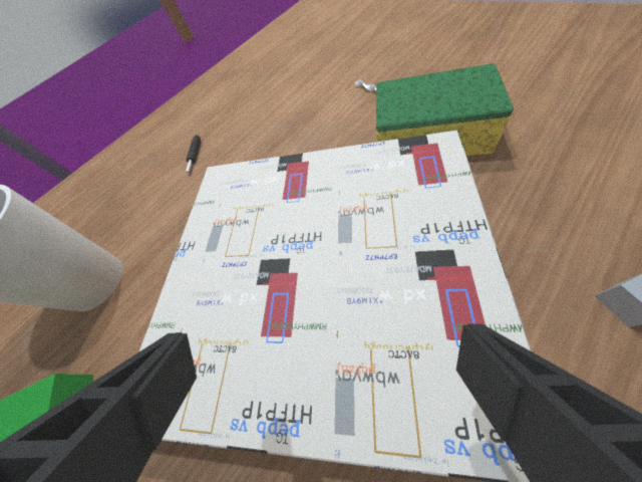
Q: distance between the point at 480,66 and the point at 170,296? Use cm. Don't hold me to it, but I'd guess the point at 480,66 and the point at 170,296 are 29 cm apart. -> 28.9 cm
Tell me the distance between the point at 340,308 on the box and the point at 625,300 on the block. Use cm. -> 14.4 cm
